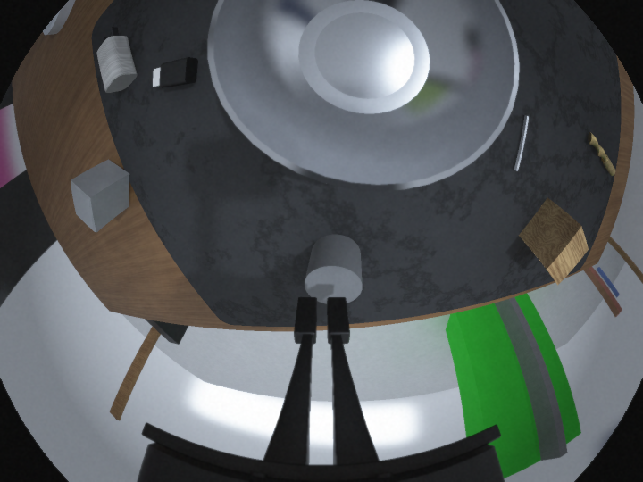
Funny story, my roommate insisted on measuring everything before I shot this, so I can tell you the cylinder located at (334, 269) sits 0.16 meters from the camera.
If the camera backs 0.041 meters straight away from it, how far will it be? It works out to 0.201 meters.
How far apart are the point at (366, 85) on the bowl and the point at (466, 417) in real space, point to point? The straight-line distance between the point at (366, 85) on the bowl and the point at (466, 417) is 2.364 meters.
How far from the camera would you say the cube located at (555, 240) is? The cube located at (555, 240) sits 0.119 meters from the camera.
